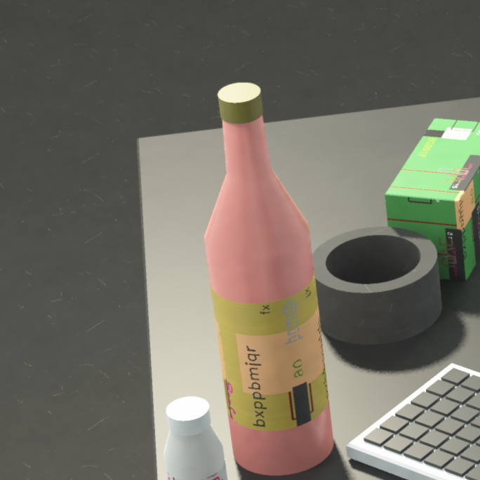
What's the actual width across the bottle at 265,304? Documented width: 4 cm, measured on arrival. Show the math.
Real size = 4.0 cm (given)
Answer: 4.0 cm
